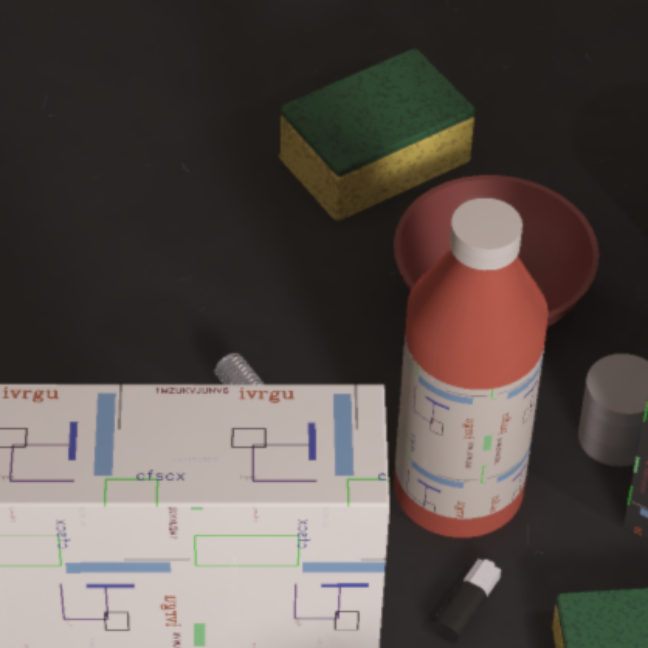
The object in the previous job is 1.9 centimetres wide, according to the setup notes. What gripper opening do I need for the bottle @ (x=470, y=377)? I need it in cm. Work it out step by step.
Depth ≈ 114.6 cm
Endpoints: (404, 359), (538, 376)
Apparent size = √((538 - 404)² + (376 - 359)²) = 135 px
Focal length ≈ 2580 px
Actual size = depth × apparent size / focal length = 114.6 × 135 / 2580 = 6.0 cm
